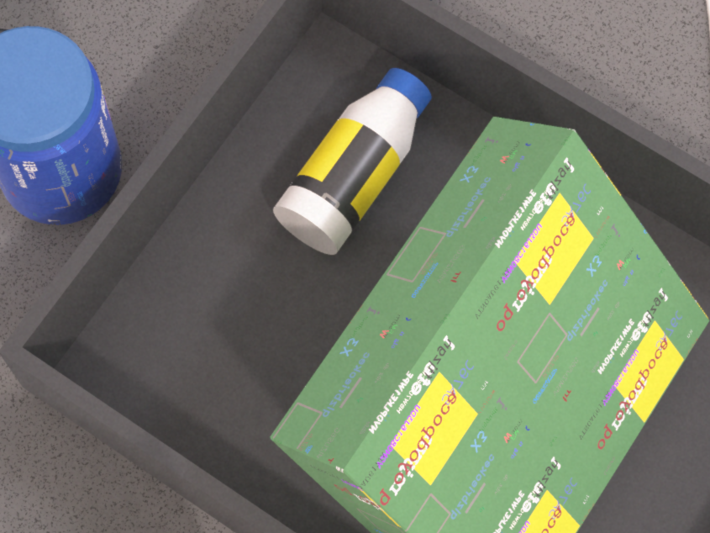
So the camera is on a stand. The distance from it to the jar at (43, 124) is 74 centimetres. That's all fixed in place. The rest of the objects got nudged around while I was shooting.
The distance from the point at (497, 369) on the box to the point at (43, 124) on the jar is 24 centimetres.
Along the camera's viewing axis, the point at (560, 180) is 71 centimetres out.
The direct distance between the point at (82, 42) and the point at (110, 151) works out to 10 centimetres.
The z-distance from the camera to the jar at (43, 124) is 74 centimetres.
